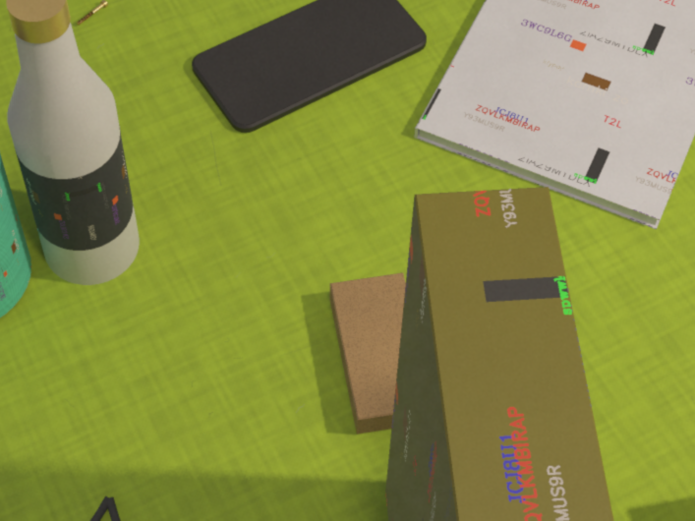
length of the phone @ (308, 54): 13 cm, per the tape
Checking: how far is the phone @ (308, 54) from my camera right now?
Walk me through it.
Real size = 13.0 cm (from the question)
Edges: (212, 98), (403, 7)
Apparent size = √((403 − 212)² + (98 − 7)²) = 212 px
Focal length ≈ 1470 px
Depth = focal length × real size / apparent size = 1470 × 13.0 / 212 = 90.1 cm
